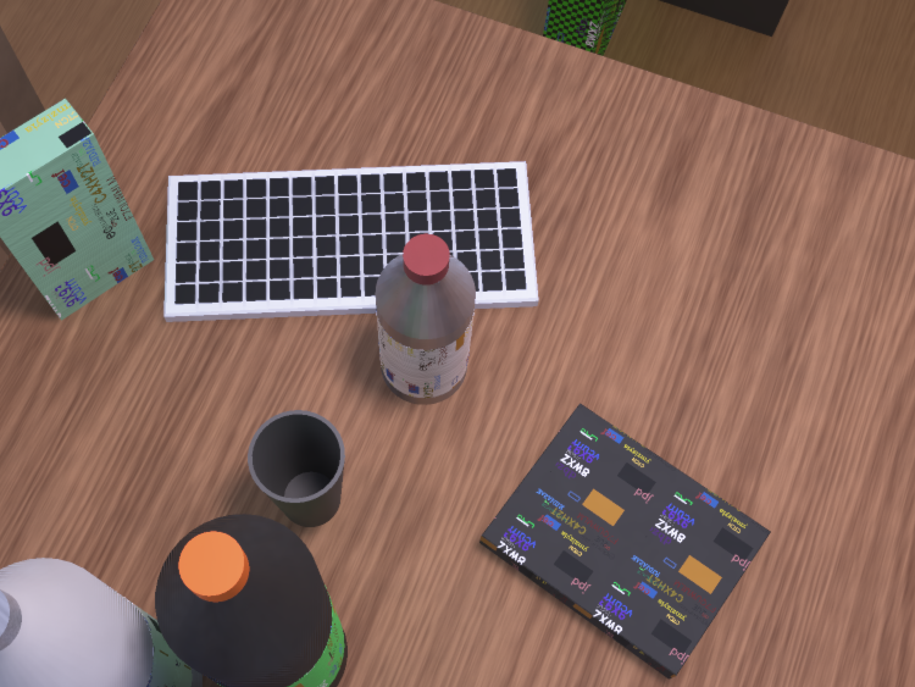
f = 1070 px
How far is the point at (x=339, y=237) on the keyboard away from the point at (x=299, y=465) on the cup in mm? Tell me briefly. It comes to 198 mm.
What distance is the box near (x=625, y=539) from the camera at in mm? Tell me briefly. 788 mm or so.
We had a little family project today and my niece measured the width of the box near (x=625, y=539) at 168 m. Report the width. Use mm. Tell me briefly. About 168 mm, going by the photo. Is 168 m a typo?
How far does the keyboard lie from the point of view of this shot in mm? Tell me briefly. Roughly 878 mm.
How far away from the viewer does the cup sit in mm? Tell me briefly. About 812 mm.
